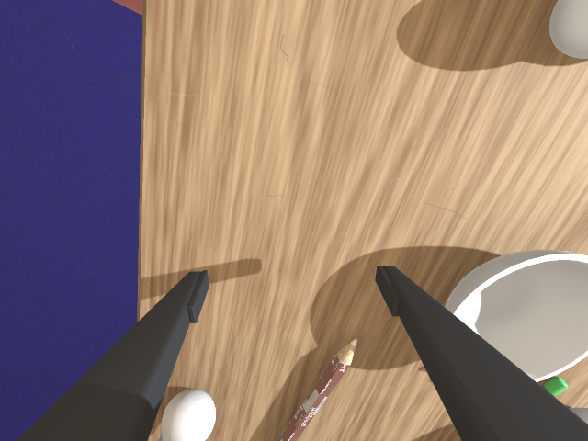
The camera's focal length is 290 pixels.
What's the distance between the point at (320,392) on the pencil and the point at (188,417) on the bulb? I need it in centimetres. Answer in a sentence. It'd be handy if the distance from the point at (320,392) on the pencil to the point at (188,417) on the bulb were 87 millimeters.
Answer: As the crow flies, the point at (320,392) on the pencil to the point at (188,417) on the bulb is 7.4 cm.
